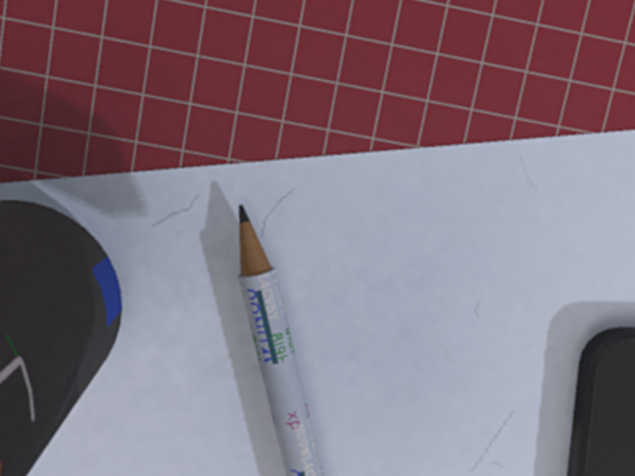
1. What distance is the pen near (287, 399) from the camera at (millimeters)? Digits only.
164
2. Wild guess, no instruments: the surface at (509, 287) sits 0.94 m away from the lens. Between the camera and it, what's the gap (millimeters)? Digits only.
176
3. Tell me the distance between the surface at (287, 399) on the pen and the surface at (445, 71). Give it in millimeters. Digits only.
93
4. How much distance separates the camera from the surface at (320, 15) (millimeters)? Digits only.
161
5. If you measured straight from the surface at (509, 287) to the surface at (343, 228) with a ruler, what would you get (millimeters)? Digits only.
48
